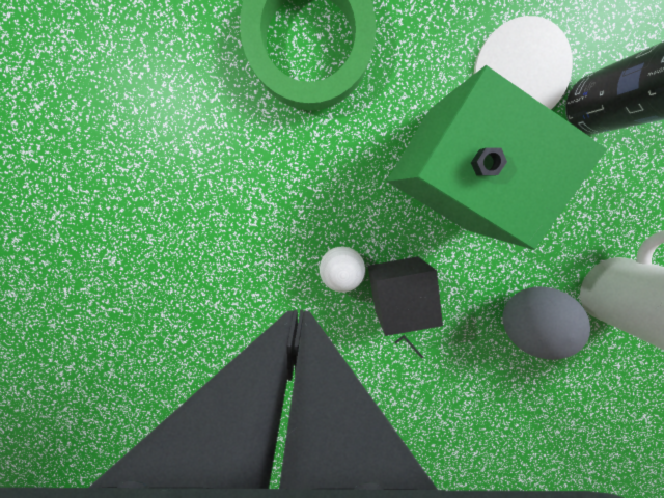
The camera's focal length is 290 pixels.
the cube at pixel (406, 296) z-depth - 25.1 centimetres
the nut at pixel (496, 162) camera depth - 18.2 centimetres
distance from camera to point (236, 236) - 29 centimetres
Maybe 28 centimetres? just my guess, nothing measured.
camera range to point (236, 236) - 29 centimetres
